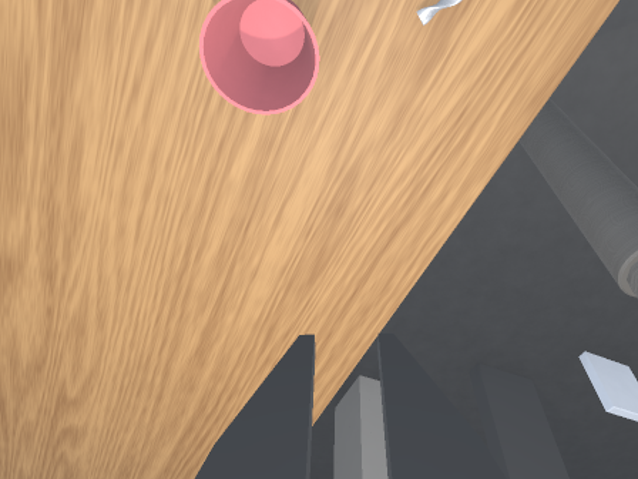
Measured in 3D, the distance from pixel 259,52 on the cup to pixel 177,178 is 16 centimeters.
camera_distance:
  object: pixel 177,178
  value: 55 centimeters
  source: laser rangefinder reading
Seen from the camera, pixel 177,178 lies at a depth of 55 centimeters.
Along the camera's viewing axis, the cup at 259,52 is 46 centimeters out.
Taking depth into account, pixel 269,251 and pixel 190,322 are 18 centimeters apart.
